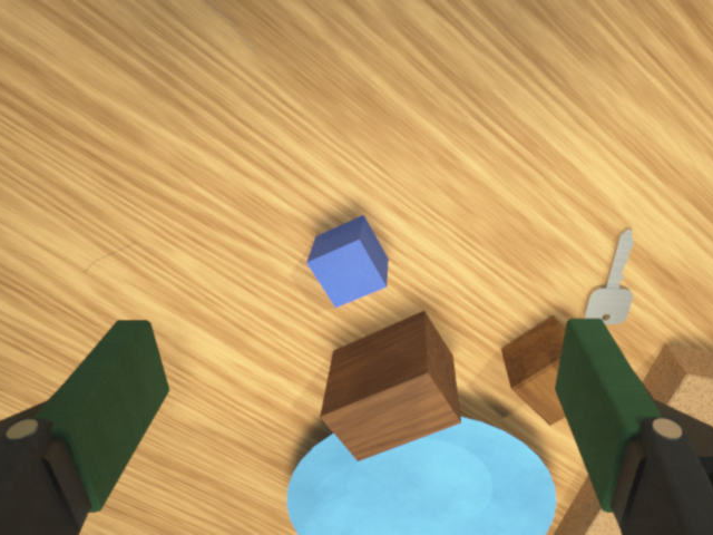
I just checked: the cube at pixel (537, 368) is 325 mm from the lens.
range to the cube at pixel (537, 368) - 325 mm
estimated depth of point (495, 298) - 349 mm
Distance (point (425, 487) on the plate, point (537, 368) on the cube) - 180 mm
